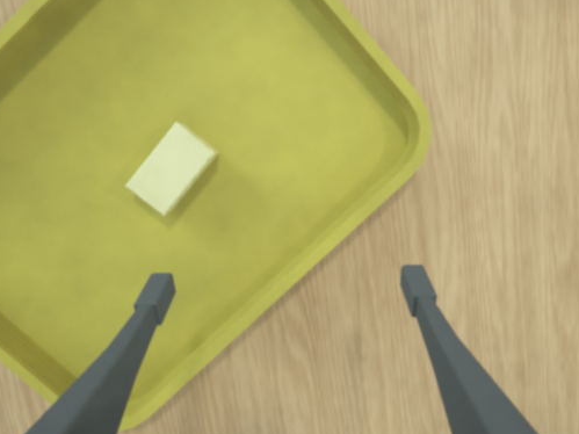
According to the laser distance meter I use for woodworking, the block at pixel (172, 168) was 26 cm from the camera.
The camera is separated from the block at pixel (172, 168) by 26 cm.
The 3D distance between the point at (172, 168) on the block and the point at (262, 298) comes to 9.9 cm.
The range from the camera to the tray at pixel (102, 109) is 27.3 cm.
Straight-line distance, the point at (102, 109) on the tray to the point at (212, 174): 8 cm.
